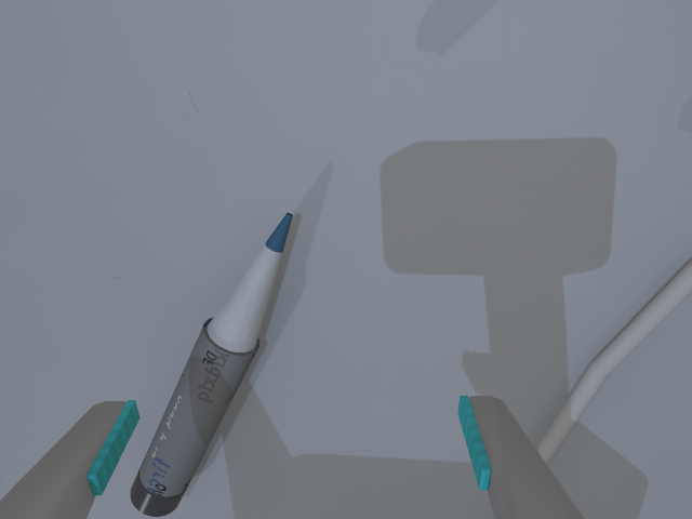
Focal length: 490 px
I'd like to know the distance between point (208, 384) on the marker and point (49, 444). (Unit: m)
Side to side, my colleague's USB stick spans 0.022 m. 0.087 m
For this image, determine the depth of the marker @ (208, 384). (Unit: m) 0.136 m
